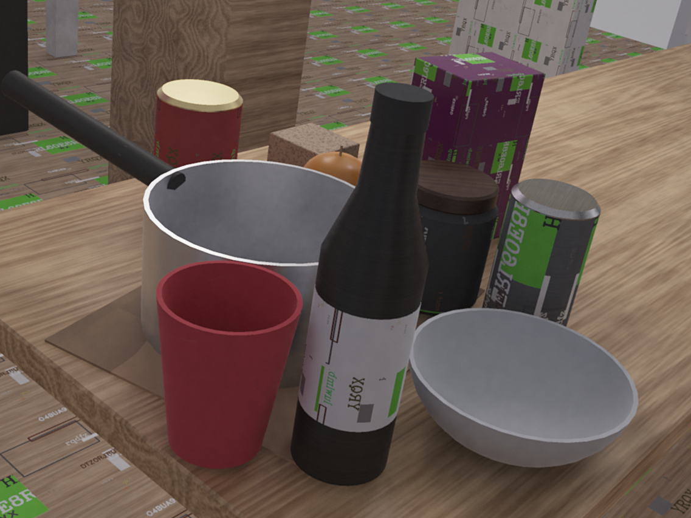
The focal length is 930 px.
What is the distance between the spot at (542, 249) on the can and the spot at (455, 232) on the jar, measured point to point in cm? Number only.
6.8

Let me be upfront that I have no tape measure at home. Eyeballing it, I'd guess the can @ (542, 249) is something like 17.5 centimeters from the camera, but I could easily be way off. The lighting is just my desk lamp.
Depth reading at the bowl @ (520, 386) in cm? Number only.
65.5

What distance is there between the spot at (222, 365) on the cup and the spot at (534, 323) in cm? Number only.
26

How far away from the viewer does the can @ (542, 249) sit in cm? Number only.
66.4

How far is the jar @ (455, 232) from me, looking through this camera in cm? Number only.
69.7

